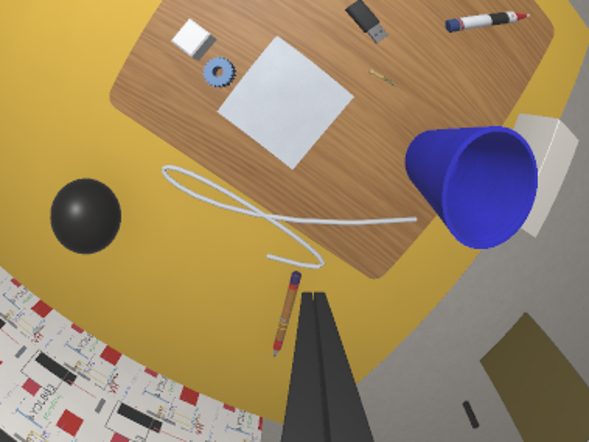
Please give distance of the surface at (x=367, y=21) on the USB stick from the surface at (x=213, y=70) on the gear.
123 mm
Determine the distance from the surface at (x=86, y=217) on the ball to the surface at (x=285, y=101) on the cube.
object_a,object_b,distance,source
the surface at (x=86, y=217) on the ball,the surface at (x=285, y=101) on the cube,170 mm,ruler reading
170 mm
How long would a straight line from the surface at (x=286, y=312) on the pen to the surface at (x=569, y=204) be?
1815 mm
